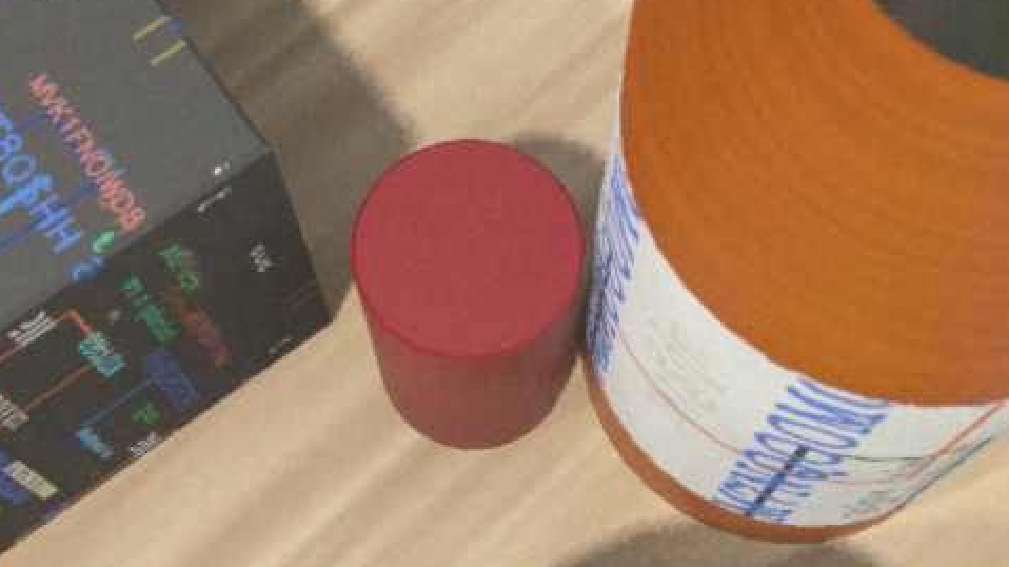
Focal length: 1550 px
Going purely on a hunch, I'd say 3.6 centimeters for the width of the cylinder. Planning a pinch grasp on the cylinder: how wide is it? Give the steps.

Depth ≈ 17.2 cm
Endpoints: (354, 276), (577, 310)
Apparent size = √((577 − 354)² + (310 − 276)²) = 226 px
Actual size = depth × apparent size ÷ focal length = 17.2 × 226 ÷ 1550 = 2.5 cm
